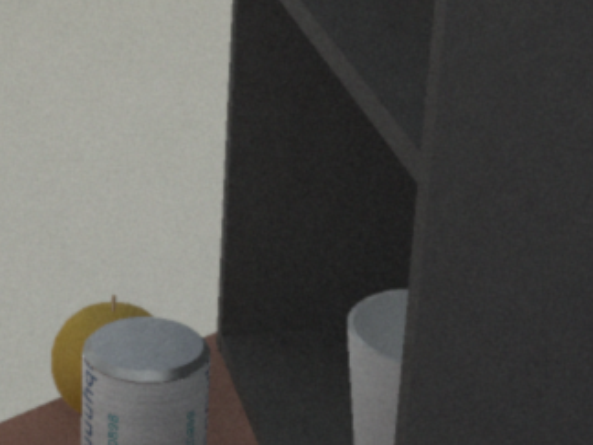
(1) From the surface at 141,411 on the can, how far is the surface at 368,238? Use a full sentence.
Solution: The surface at 141,411 on the can and the surface at 368,238 are 11.7 inches apart.
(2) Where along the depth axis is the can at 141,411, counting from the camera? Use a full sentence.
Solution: In camera coordinates, the can at 141,411 has a depth of 35.4 inches.
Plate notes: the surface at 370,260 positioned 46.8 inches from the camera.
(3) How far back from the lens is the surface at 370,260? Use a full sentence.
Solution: The scene depth at the surface at 370,260 is 46.8 inches.
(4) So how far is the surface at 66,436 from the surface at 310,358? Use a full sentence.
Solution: Measured in 3D, the distance from the surface at 66,436 to the surface at 310,358 is 6.9 inches.
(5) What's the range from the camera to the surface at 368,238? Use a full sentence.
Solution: The surface at 368,238 has a depth from the camera of 46.5 inches.
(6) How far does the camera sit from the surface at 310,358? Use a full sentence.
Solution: The camera sees the surface at 310,358 at a depth of 45.9 inches.
